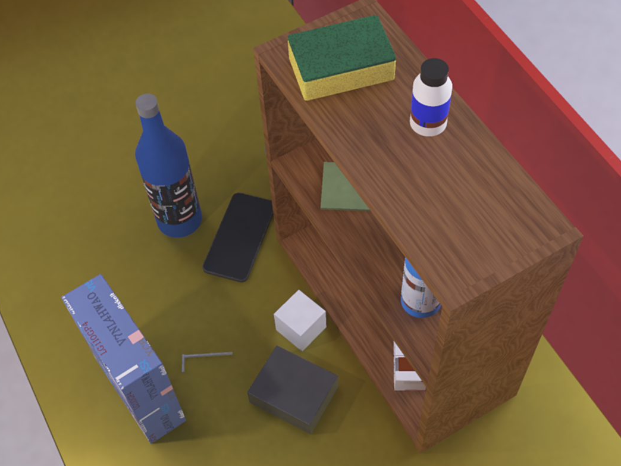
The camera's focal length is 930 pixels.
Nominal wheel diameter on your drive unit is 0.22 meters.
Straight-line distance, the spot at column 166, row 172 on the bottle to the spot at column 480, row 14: 0.65 meters.
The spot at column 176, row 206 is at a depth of 1.46 meters.
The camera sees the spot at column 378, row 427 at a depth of 1.35 meters.
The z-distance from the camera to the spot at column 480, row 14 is 1.63 meters.
